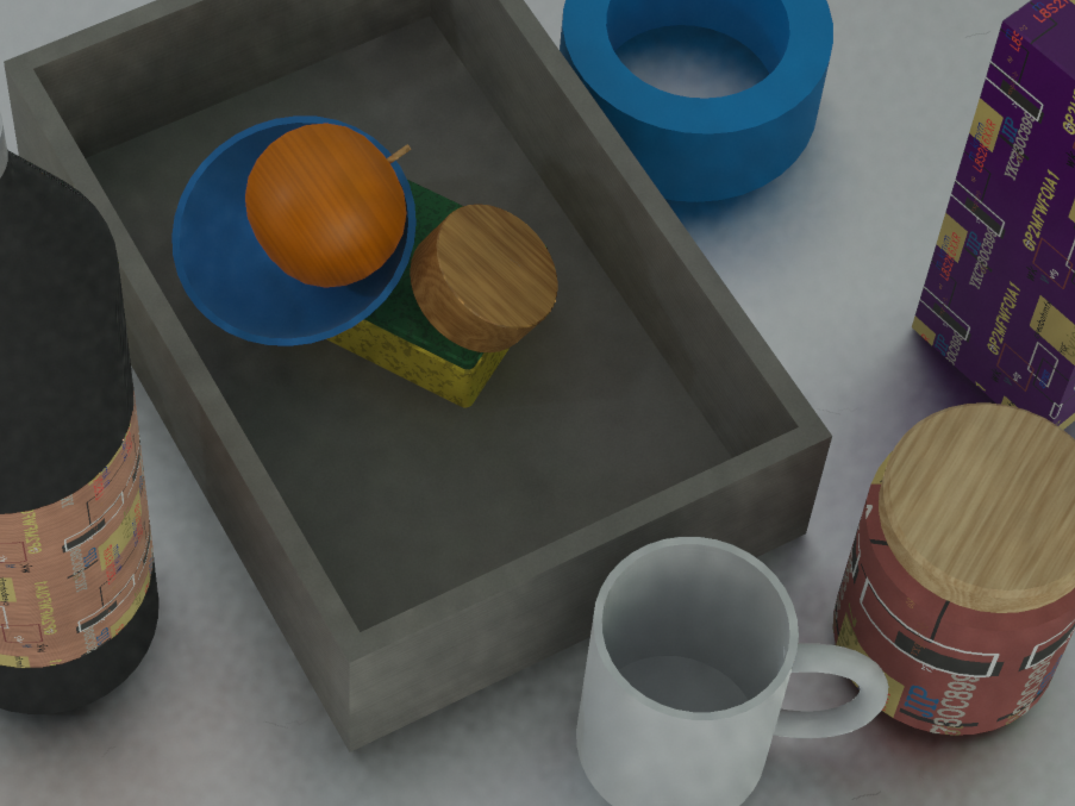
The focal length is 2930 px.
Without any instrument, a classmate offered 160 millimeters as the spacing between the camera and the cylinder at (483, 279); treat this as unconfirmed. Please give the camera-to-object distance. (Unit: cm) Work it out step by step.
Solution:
True size ~ 5.3 cm
Edge pixels: (434, 229), (533, 327)
Size in the image = sqrt((533 - 434)**2 + (327 - 229)**2) = 139 px
Distance = focal length * true size / size in the image = 2930 * 5.3 / 139 = 111.7 cm
